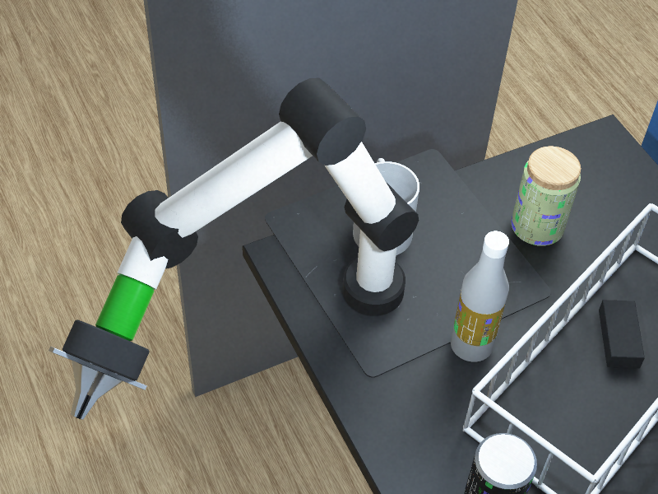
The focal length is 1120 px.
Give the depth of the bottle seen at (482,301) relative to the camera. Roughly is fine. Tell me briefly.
1.4 m, roughly.
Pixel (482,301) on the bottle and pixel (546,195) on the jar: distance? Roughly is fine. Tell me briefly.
Around 0.2 m, point to point.
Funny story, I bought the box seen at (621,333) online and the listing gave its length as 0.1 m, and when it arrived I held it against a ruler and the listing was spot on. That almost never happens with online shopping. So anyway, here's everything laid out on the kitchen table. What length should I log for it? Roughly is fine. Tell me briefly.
Using the given value, 0.1 m.
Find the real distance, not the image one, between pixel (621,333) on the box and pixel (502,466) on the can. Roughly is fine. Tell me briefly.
Straight line: 0.3 m.
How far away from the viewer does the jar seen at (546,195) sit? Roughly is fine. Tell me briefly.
The camera is 1.6 m from the jar seen at (546,195).
